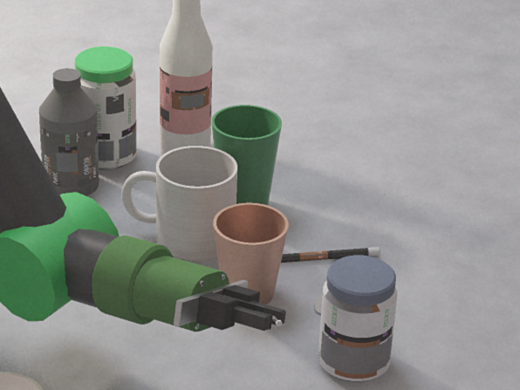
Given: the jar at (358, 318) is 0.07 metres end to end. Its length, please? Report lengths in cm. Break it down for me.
True span ≈ 7.0 cm (your figure)
Answer: 7.0 cm
